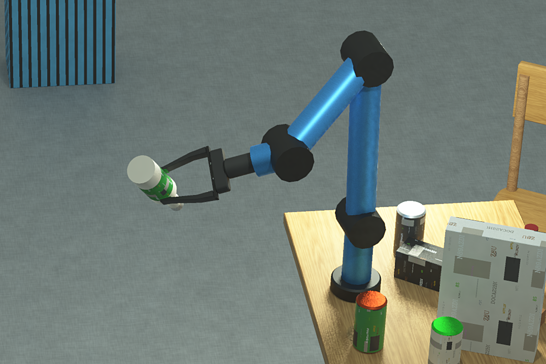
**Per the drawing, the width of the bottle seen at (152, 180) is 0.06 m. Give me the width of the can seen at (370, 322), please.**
0.07 m

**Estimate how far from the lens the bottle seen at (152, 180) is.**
4.98 m

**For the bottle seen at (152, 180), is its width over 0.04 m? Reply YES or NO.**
YES

